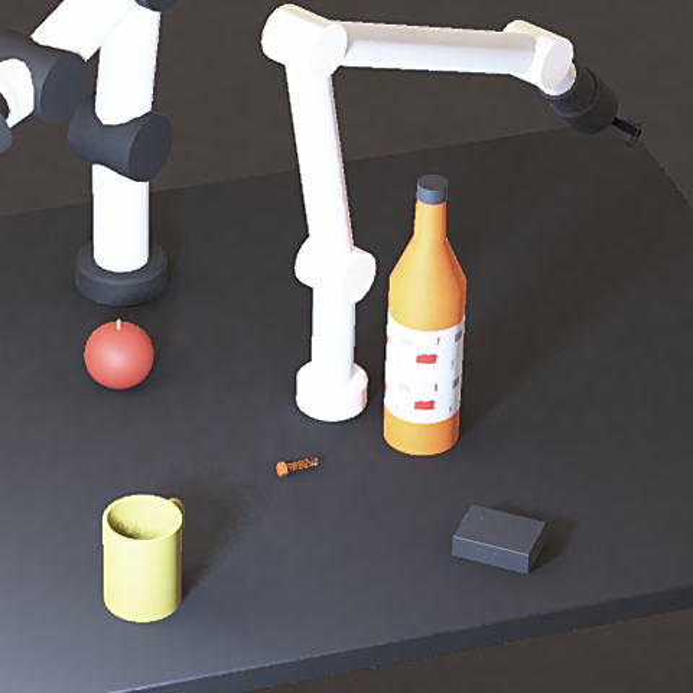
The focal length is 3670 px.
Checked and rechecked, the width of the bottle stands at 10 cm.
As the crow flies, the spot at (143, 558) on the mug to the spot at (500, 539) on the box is 49 cm.
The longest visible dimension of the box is 11 cm.
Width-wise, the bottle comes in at 10 cm.
